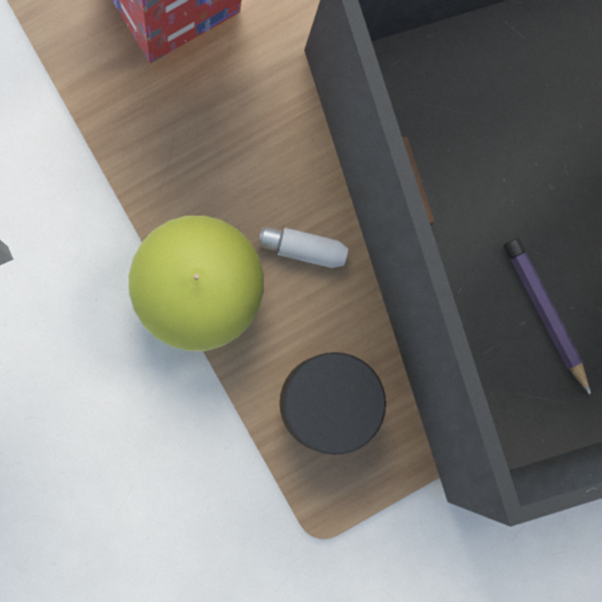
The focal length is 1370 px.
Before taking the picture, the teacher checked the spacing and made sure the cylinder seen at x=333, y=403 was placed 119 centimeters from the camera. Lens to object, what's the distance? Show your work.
Distance ≈ 119.0 cm (given)
No estimate is needed, so the answer is 119.0 cm.
